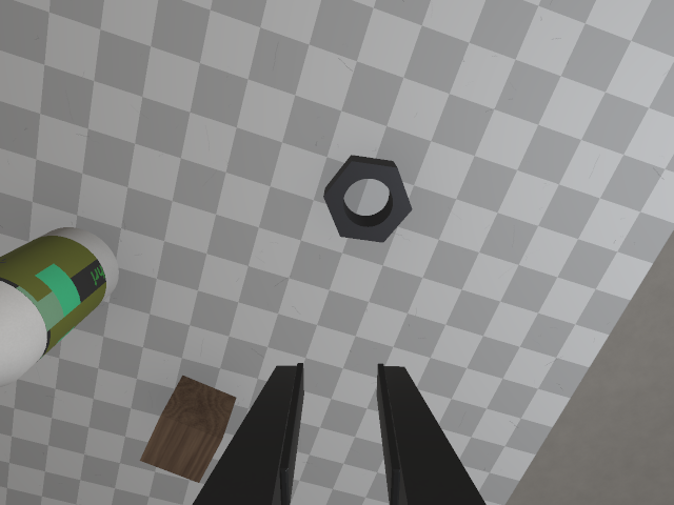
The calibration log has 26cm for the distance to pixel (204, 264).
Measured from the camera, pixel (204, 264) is 26cm away.
